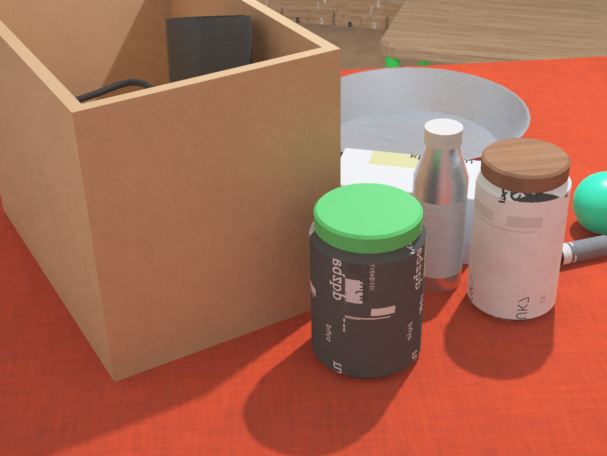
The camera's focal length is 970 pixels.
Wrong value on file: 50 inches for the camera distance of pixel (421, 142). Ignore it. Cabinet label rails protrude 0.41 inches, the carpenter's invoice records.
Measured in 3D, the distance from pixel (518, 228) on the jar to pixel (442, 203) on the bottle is 2.7 inches.
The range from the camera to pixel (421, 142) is 41.3 inches.
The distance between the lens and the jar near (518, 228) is 28.8 inches.
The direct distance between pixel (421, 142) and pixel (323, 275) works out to 15.6 inches.
